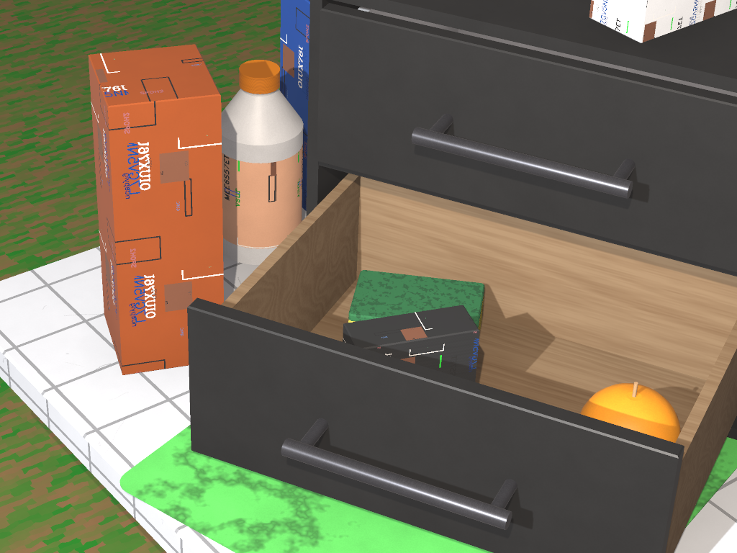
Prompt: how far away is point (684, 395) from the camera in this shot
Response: 1150 millimetres.

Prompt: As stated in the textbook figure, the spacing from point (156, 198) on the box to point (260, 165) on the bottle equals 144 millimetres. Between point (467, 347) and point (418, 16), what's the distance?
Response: 194 millimetres.

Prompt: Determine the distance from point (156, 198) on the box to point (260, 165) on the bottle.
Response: 144 millimetres.

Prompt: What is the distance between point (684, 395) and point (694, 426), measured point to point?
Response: 160 millimetres.

